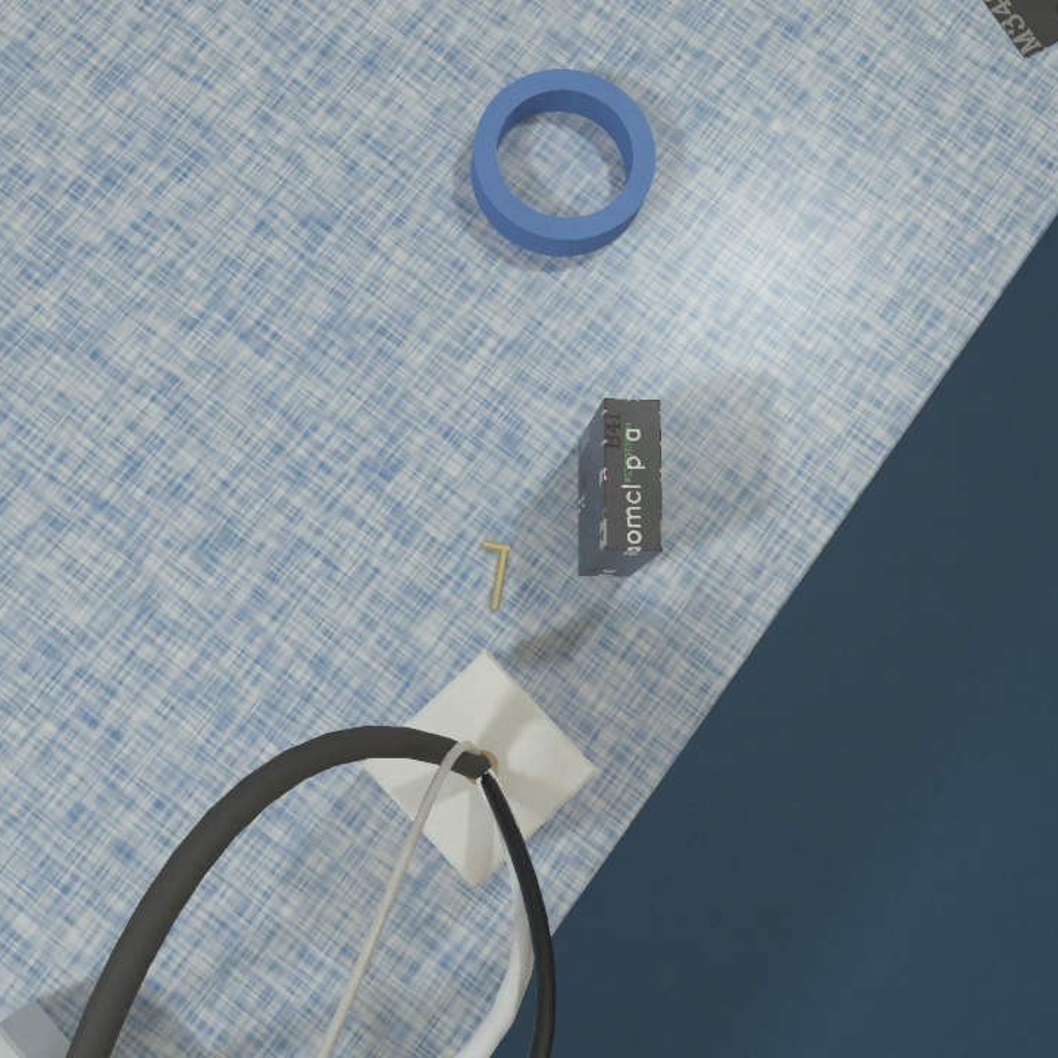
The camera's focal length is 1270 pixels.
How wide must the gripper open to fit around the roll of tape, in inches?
The span of the roll of tape from edge to edge is 4 inches.
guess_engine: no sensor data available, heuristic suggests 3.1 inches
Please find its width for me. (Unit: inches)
Measured across, the roll of tape comes to 4 inches.
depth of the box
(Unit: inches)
Measured from the camera, the box is 23.8 inches away.
